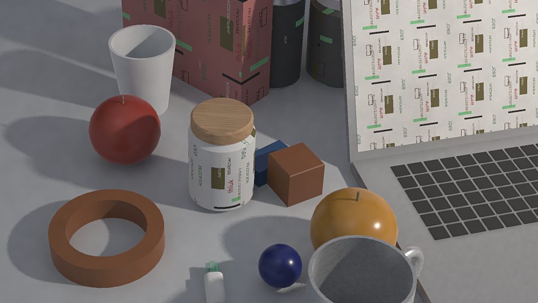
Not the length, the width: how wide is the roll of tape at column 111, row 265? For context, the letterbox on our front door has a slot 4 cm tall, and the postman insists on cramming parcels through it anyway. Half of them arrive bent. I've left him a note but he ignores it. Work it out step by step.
Distance ≈ 80.0 cm
Edges: (49, 243), (164, 233)
Size in the image = √((164 - 49)² + (243 - 233)²) = 115 px
Focal length ≈ 870 px
Actual size = distance × size in the image / focal length = 80.0 × 115 / 870 = 10.6 cm
